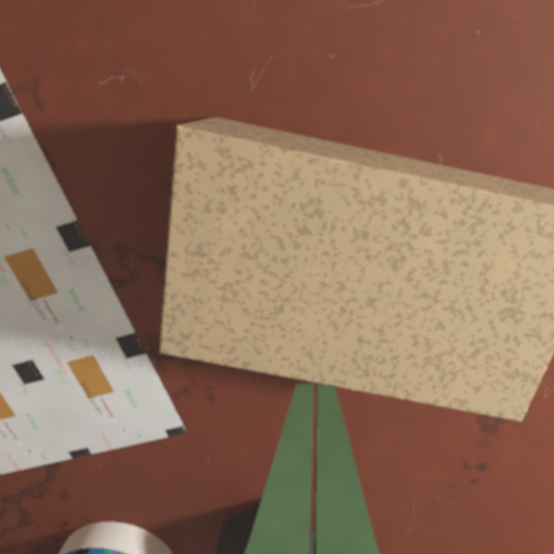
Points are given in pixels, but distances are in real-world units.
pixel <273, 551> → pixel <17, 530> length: 11.1 inches
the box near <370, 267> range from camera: 5.4 inches
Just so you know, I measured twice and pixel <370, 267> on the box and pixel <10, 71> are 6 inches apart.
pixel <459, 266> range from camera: 5.2 inches
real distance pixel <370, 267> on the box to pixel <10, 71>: 6 inches
